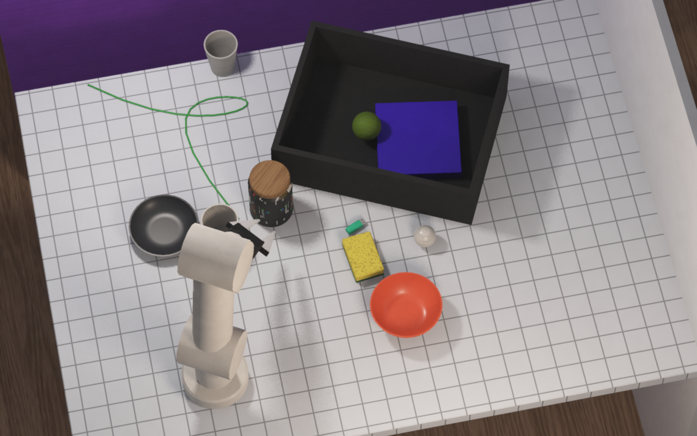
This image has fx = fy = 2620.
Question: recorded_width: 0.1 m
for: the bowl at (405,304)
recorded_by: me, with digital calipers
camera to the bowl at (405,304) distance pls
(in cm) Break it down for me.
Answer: Actual span ≈ 10.0 cm (your figure)
Endpoints: (381, 280), (430, 328)
Apparent span = √((430 - 381)² + (328 - 280)²) = 69 px
Depth = focal length · actual span / apparent span = 2620 · 10.0 / 69 = 379.7 cm
